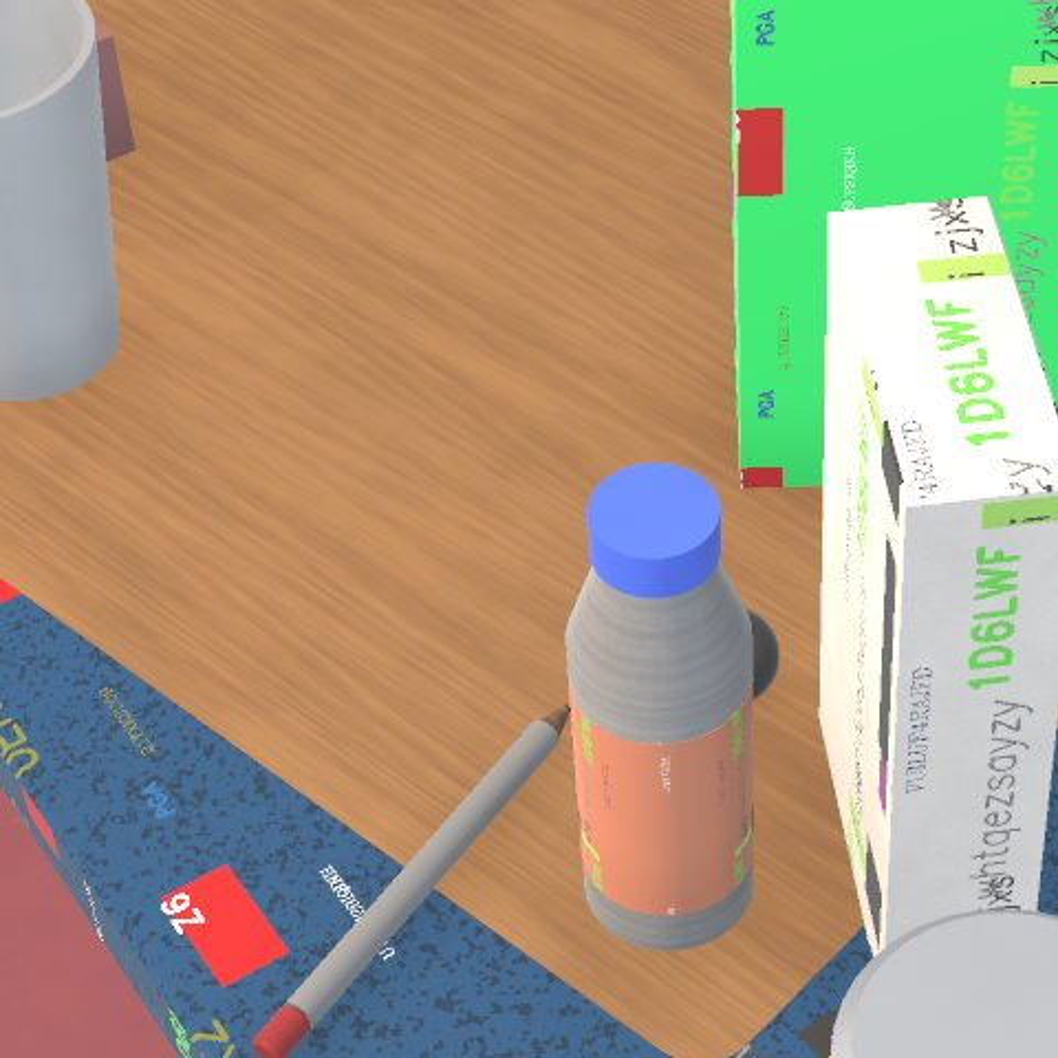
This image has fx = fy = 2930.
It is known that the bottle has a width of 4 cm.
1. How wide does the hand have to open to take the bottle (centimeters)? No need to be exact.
4 cm
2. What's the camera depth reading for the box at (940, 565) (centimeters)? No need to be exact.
58 cm
